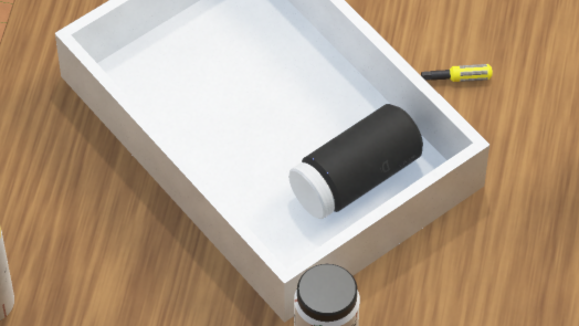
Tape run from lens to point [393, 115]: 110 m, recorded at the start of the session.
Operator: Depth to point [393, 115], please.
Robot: I think there's been a mix-up: it looks like 2.35 m, not 110 m.
